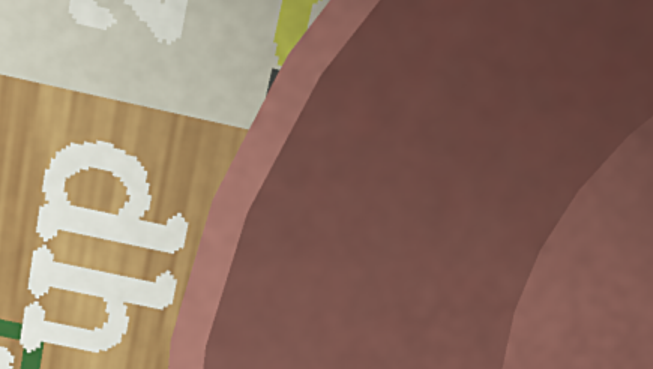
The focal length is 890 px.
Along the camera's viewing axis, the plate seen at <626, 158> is 90 millimeters out.
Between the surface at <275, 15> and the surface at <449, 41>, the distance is 24 millimeters.
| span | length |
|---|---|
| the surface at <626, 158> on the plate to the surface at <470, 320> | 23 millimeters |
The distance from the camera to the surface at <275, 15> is 88 millimeters.
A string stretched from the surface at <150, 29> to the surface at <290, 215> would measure 28 millimeters.
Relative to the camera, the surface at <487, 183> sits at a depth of 84 millimeters.
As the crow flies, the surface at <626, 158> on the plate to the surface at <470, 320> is 23 millimeters.
